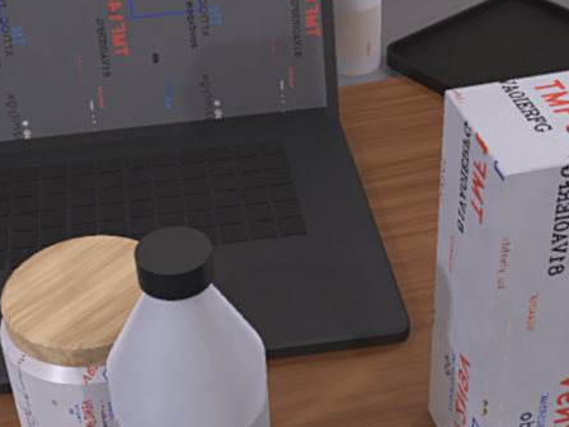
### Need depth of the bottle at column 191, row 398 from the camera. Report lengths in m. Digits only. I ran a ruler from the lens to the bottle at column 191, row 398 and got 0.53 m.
0.53

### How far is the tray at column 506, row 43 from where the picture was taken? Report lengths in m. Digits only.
1.11

